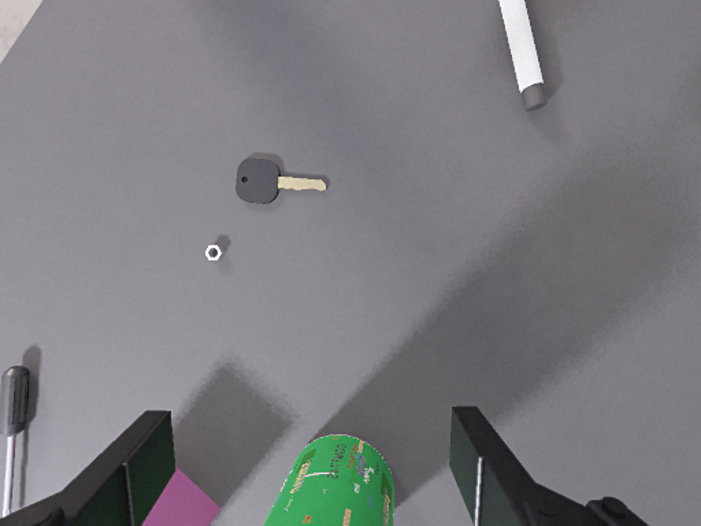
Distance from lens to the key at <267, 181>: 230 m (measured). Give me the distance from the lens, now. Roughly 233 millimetres. The 230 m figure must have the wrong number or unit.
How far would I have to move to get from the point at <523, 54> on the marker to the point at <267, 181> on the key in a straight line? 166 millimetres
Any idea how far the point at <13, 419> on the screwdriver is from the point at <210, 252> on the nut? 180 millimetres
